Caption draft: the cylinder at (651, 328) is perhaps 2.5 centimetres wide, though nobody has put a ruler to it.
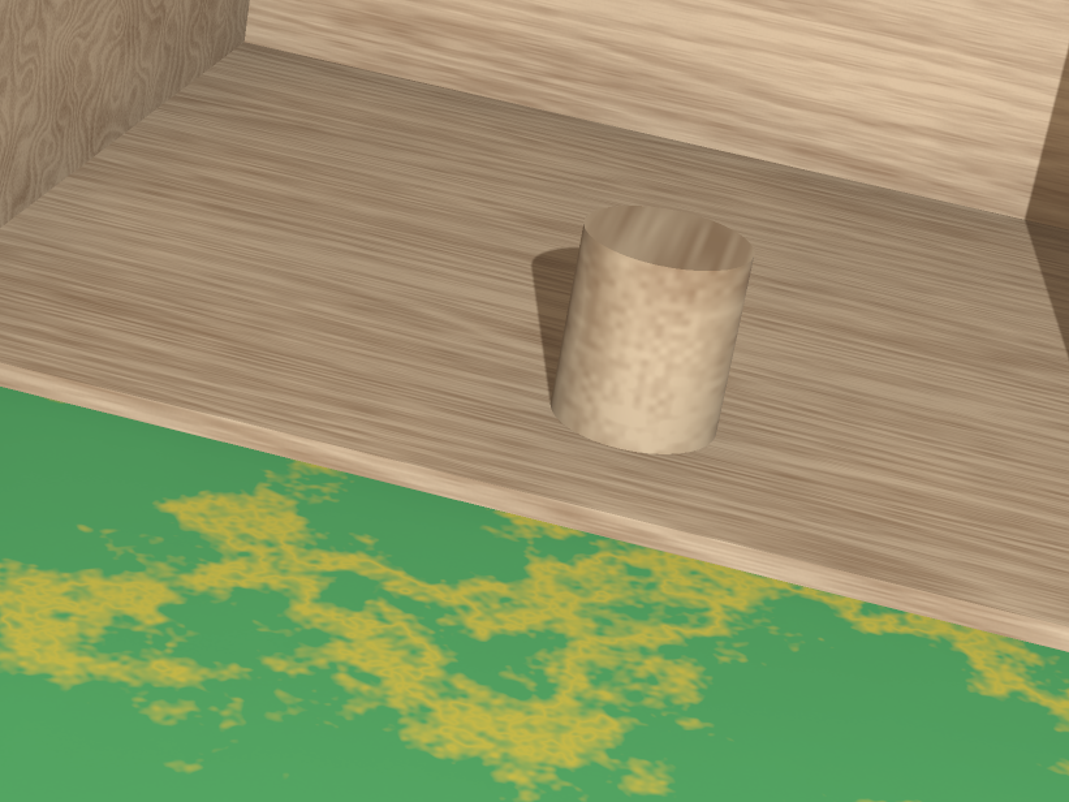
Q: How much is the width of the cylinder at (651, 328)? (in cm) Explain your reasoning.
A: Distance ≈ 63.7 cm
Edges: (567, 313), (733, 346)
Size in the image = √((733 − 567)² + (346 − 313)²) = 169 px
Focal length ≈ 2670 px
Physical size = distance × size in the image / focal length = 63.7 × 169 / 2670 = 4.0 cm
